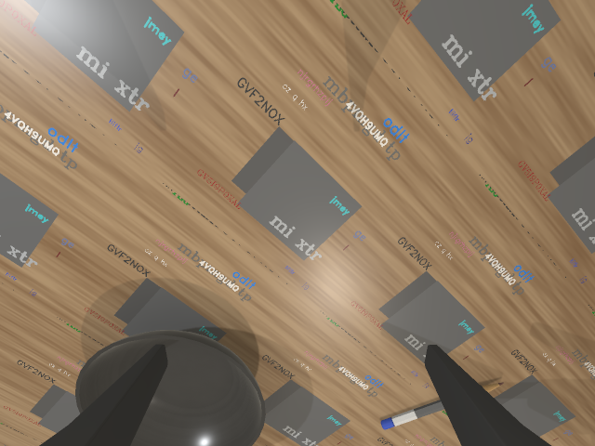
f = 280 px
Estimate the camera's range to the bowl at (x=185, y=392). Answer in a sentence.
It's roughly 257 millimetres from the lens.

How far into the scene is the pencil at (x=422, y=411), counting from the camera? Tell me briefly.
Somewhere near 262 millimetres.

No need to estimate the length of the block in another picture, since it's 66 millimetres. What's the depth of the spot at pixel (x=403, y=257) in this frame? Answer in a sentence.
The spot at pixel (x=403, y=257) sits about 214 millimetres away.

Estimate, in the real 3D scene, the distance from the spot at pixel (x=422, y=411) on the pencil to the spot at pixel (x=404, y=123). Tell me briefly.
About 259 millimetres apart.

